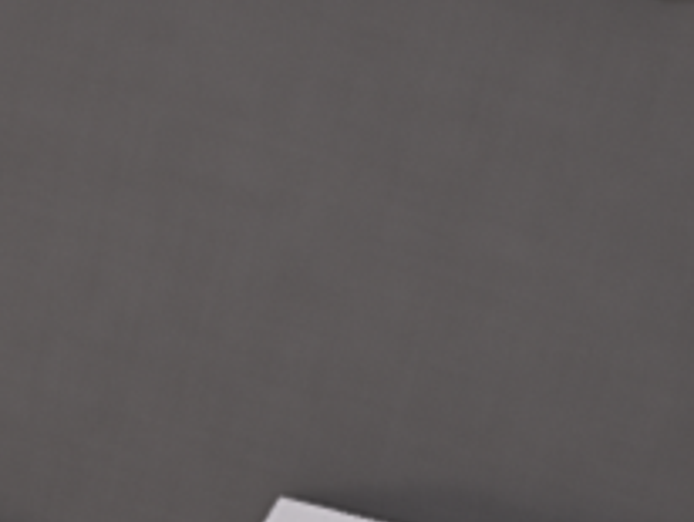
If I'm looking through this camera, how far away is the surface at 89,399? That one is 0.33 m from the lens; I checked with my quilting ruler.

0.33 m

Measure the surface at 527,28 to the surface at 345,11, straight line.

0.037 m

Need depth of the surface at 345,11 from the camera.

0.29 m

